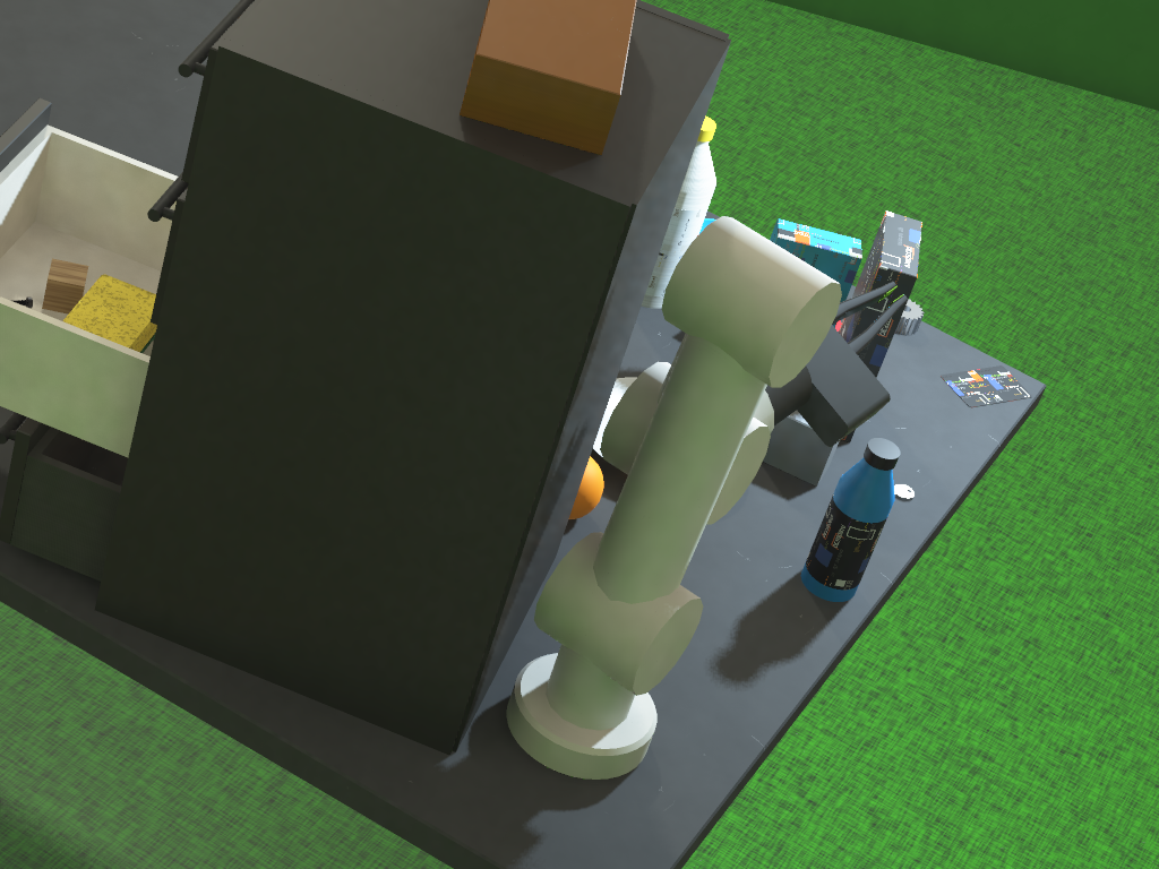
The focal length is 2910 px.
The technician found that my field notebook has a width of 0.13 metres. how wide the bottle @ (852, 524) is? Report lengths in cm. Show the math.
Distance from the camera ≈ 259.6 cm
Endpoints: (827, 507), (881, 530)
Size in the image = √((881 - 827)² + (530 - 507)²) = 59 px
True size = distance from the camera × size in the image / focal length = 259.6 × 59 / 2910 = 5.3 cm
